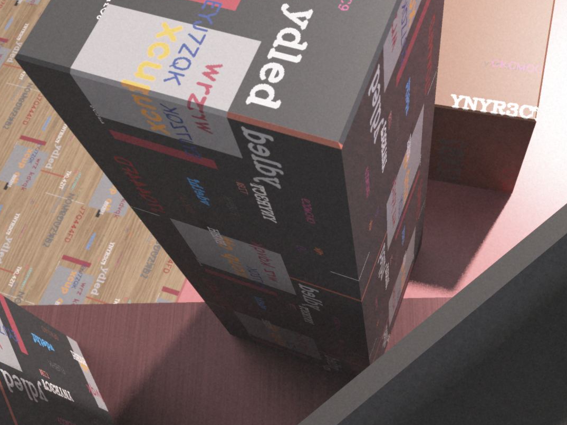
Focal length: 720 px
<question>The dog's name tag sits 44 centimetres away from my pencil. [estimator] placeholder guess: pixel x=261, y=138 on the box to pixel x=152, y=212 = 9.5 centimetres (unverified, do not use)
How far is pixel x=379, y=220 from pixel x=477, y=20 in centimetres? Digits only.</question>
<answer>15.3</answer>
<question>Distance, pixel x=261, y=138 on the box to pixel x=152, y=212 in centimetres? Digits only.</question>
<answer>7.8</answer>
